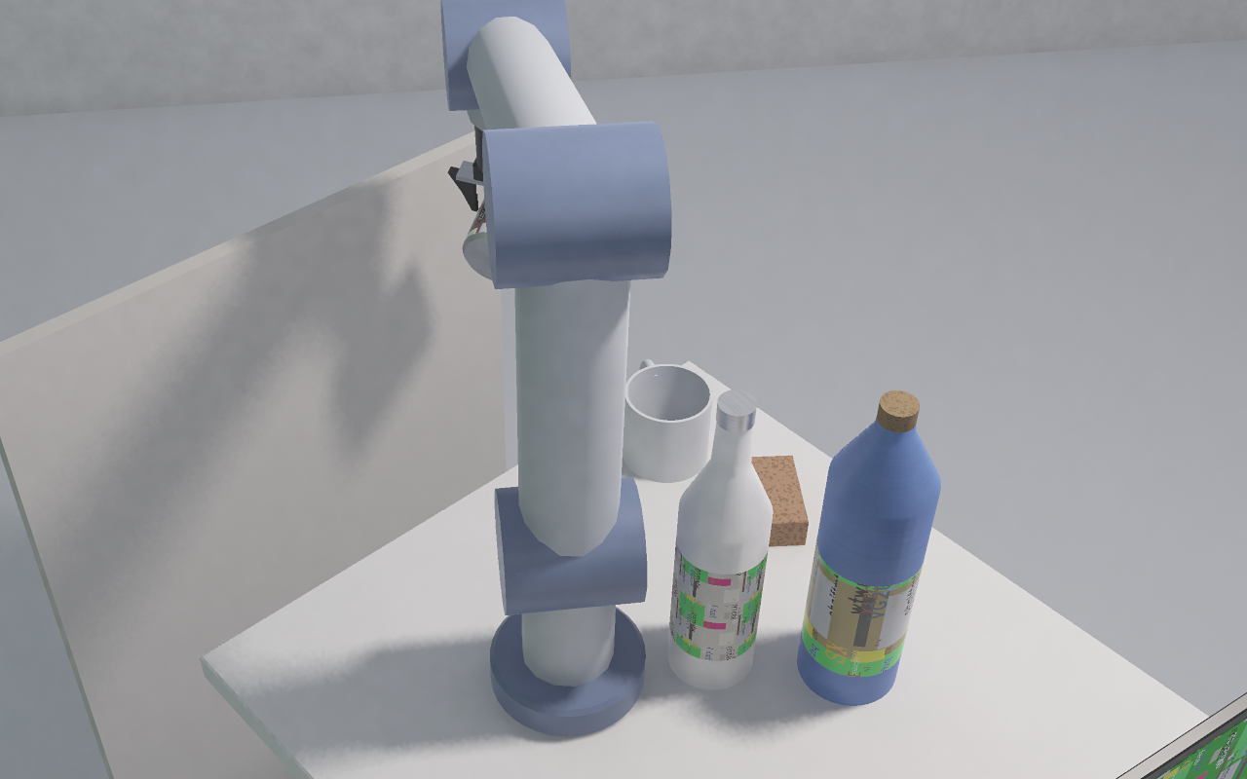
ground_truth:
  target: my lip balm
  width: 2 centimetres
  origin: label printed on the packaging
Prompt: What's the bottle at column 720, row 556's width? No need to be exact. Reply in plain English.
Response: Looks like 7 centimetres.

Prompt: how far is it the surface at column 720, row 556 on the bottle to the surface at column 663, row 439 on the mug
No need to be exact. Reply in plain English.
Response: About 28 centimetres apart.

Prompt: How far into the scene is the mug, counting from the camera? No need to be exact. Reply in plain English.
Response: 146 centimetres.

